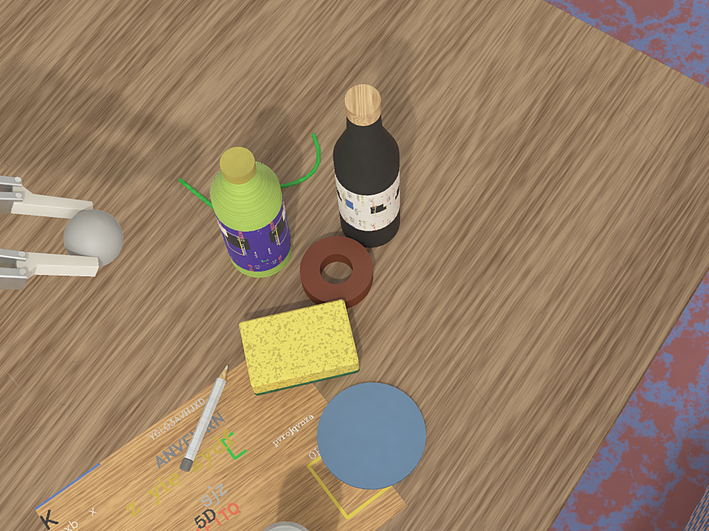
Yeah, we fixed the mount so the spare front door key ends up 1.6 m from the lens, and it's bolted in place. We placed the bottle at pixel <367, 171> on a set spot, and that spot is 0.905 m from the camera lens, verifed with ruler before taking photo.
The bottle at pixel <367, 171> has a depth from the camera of 0.905 m.
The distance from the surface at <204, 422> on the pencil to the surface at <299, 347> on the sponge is 0.097 m.
